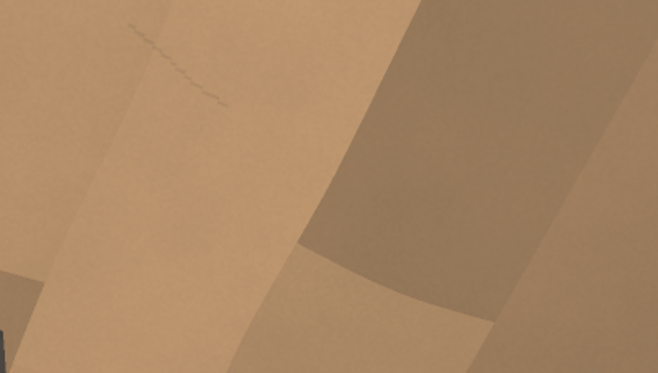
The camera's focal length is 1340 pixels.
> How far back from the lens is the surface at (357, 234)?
I'd say 213 millimetres.
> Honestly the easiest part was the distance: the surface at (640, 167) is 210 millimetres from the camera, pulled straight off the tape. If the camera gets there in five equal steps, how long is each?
That comes to 42 millimetres.
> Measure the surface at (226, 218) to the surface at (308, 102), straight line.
Straight line: 23 millimetres.
